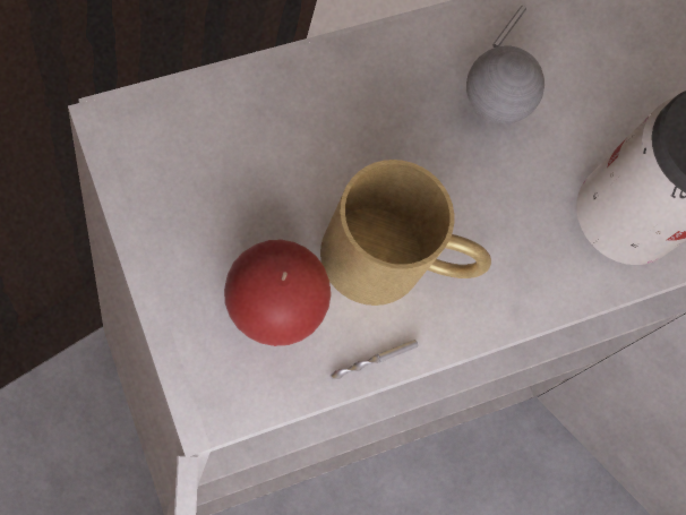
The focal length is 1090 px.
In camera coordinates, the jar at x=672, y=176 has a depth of 68.8 centimeters.
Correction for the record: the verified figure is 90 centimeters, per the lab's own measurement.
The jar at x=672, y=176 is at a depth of 90 centimeters.
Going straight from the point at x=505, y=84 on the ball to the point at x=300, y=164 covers 20.5 centimeters.
